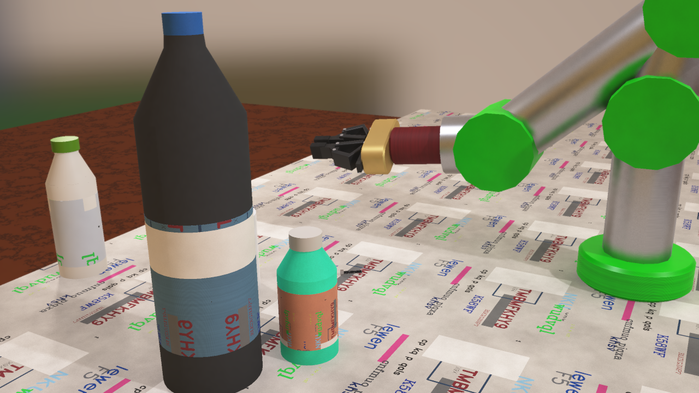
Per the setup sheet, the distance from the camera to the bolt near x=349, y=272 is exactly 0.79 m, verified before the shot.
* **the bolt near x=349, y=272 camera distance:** 0.79 m
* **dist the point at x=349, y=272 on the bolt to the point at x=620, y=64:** 0.373 m
